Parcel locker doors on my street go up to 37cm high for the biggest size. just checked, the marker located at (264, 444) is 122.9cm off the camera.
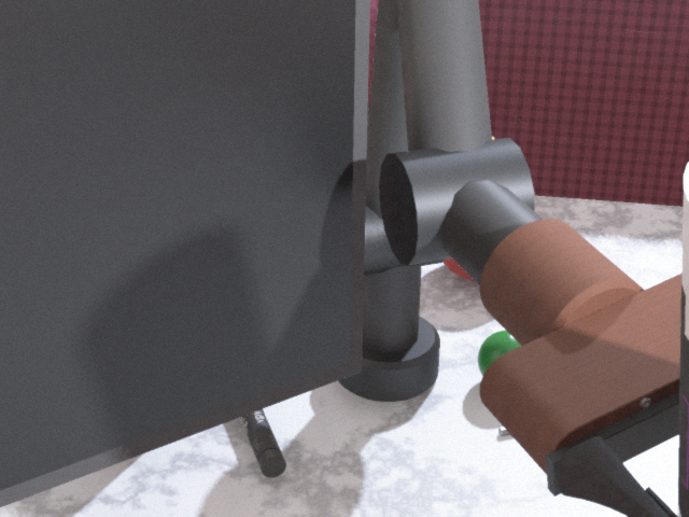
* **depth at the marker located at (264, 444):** 122.9cm.
